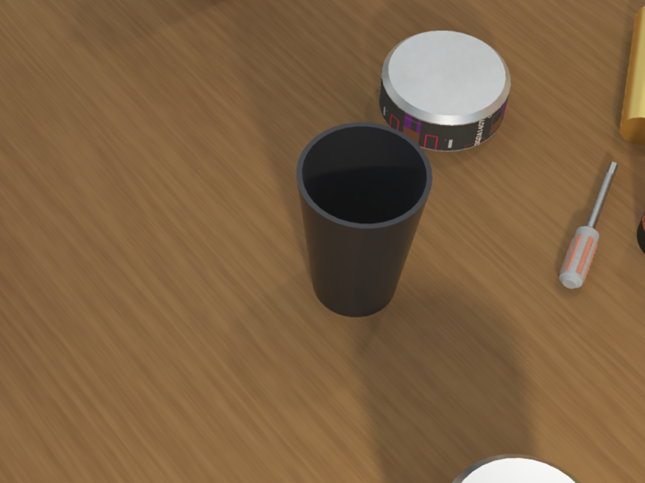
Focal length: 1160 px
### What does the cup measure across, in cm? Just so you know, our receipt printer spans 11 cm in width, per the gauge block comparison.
approximately 6.8 cm

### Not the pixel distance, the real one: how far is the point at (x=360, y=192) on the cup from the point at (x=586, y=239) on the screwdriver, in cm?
approximately 14.5 cm

